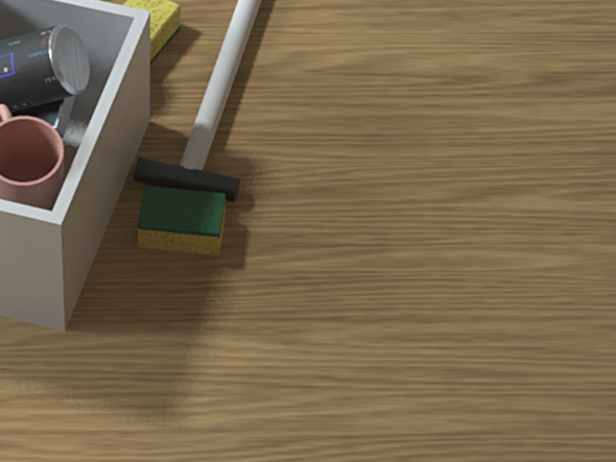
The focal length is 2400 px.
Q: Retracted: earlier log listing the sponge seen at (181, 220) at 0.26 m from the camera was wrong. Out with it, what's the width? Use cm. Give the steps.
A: Distance: about 247.9 cm
Edge pixels: (139, 216), (222, 224)
Apparent size = sqrt((222 - 139)^2 + (224 - 216)^2) = 83 px
Actual size = distance * apparent size / focal length = 247.9 * 83 / 2400 = 8.6 cm
